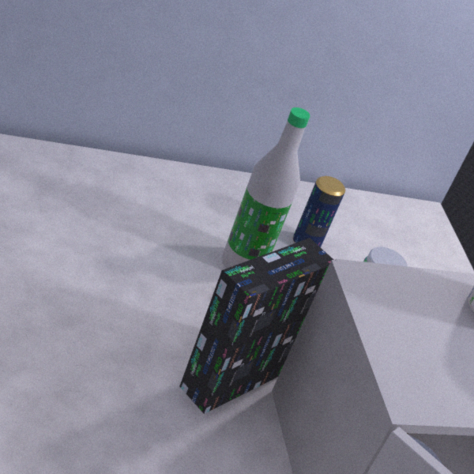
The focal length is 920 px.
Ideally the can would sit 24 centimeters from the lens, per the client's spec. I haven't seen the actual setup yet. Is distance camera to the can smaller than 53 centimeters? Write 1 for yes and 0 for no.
0
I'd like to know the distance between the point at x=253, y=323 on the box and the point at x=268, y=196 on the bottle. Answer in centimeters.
It's about 29 centimeters.
